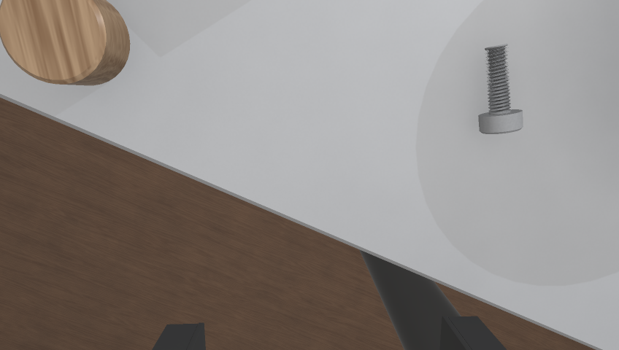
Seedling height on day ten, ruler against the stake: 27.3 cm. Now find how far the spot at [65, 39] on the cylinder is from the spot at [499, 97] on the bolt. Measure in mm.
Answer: About 151 millimetres, straight-line.
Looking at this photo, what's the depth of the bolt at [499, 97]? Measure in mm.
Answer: 136 millimetres or so.
